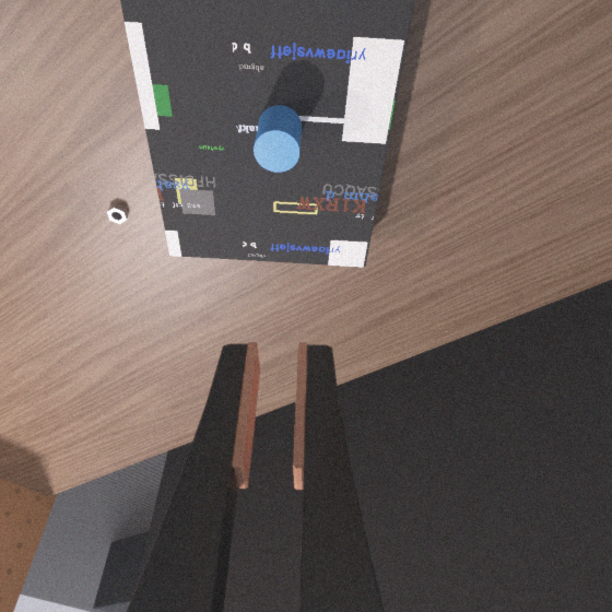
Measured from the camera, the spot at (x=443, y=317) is 472 millimeters away.
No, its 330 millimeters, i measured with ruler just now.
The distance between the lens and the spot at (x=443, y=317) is 330 millimeters.
